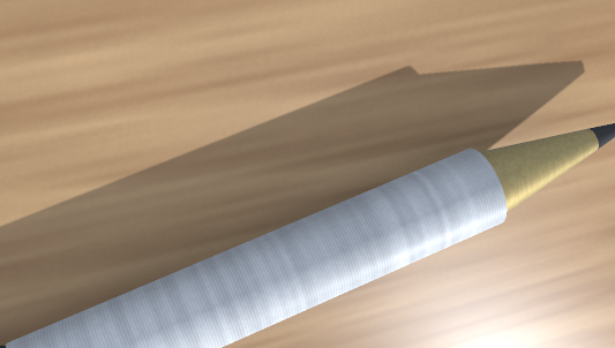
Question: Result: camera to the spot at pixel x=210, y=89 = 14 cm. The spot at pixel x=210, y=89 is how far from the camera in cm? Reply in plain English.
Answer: The distance from the camera to the spot at pixel x=210, y=89 is 14 cm.

